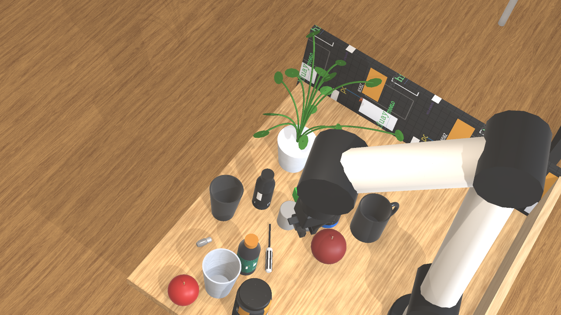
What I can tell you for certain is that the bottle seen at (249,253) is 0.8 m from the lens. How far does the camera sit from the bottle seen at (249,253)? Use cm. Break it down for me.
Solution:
Depth = 80.0 cm (from the question)
Answer: 80.0 cm
